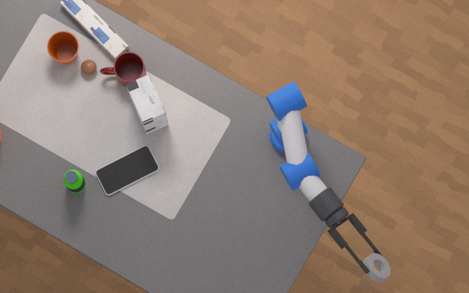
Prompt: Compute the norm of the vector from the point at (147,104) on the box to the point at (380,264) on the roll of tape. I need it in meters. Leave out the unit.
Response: 0.68

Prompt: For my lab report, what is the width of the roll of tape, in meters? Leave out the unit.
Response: 0.06

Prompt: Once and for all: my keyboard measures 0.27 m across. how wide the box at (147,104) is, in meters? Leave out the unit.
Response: 0.06

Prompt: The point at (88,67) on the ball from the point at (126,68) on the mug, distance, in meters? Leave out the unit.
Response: 0.1

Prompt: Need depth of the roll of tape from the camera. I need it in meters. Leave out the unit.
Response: 3.93

